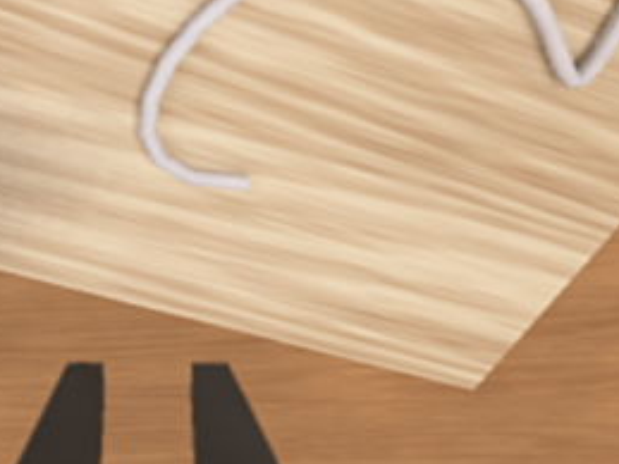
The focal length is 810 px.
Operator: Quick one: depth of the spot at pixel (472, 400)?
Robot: 0.263 m.
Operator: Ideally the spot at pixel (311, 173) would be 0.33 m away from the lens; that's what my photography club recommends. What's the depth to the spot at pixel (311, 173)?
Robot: 0.198 m.
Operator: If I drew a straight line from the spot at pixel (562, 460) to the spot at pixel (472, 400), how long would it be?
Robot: 0.046 m.
